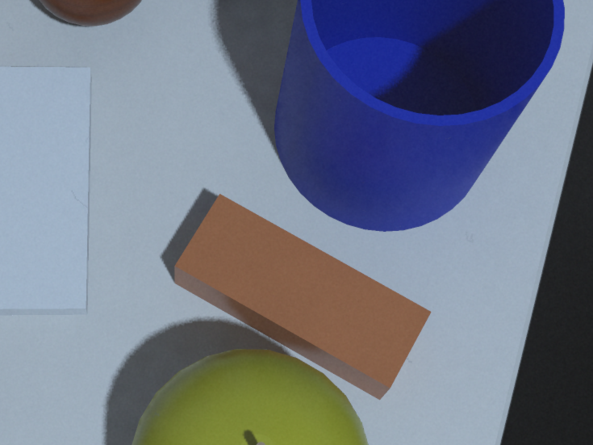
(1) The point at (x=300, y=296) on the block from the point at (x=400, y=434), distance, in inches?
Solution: 2.2 inches
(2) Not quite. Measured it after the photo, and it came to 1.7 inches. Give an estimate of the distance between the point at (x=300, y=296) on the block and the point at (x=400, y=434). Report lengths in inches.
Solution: 1.7 inches
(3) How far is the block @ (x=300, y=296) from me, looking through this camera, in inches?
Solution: 11.3 inches
